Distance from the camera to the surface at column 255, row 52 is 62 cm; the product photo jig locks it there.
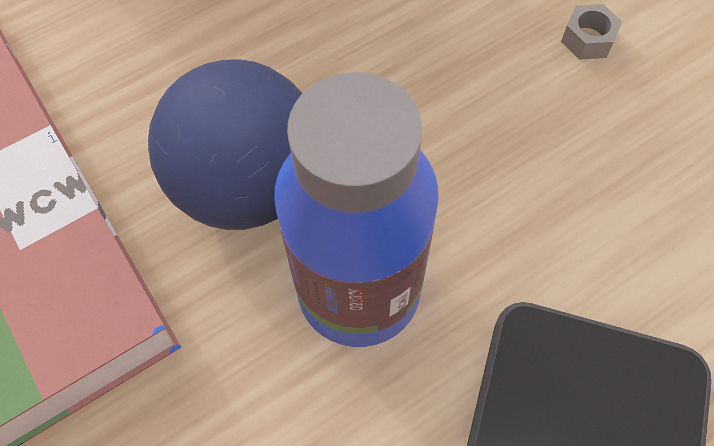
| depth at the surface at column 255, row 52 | 62 cm |
